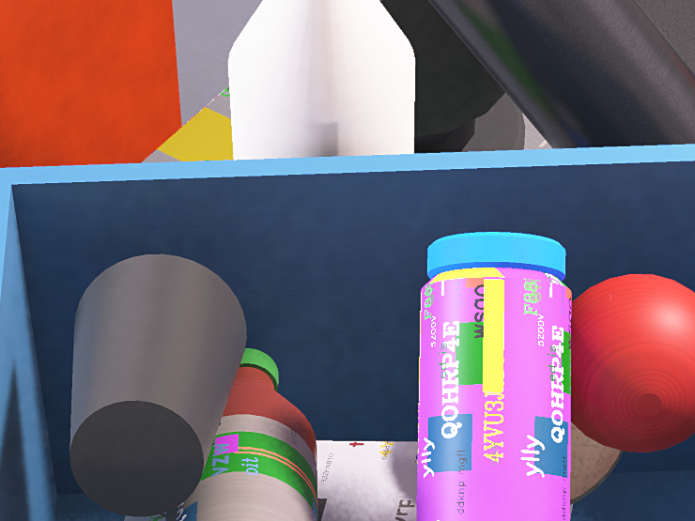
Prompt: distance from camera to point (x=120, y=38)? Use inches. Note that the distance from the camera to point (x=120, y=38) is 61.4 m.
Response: That 61.4 m doesn't fit this picture. I'd estimate 61.4 inches.

